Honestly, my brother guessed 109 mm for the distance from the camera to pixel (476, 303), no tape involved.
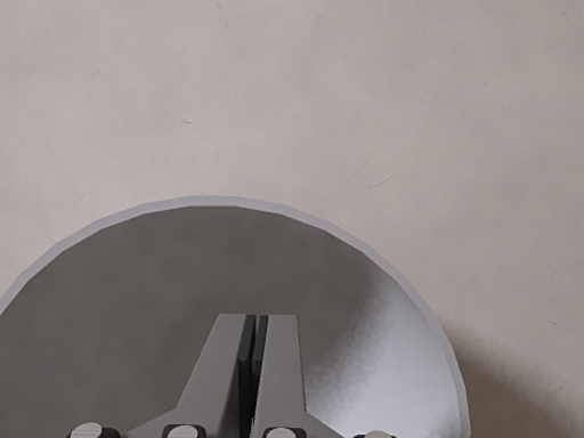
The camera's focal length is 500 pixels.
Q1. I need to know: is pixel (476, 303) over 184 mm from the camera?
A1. yes

